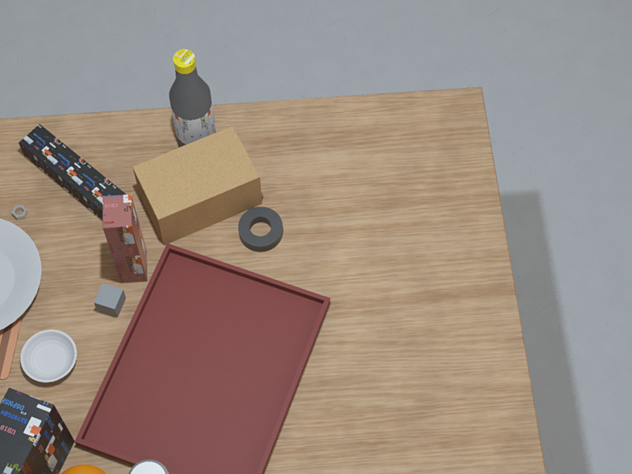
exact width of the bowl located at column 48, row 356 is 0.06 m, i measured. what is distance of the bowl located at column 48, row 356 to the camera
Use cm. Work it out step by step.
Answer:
Physical size = 6.0 cm (given)
Edge pixels: (20, 355), (76, 355)
Size in pixels = 76 - 20 = 56 px
Focal length ≈ 1270 px
Depth = focal length × physical size / size in pixels = 1270 × 6.0 / 56 = 136.1 cm
